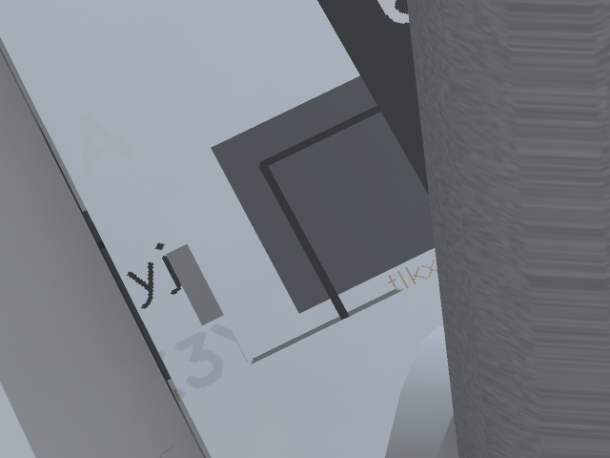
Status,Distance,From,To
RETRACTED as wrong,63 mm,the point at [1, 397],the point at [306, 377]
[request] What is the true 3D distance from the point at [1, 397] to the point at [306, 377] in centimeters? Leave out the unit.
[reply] 7.5
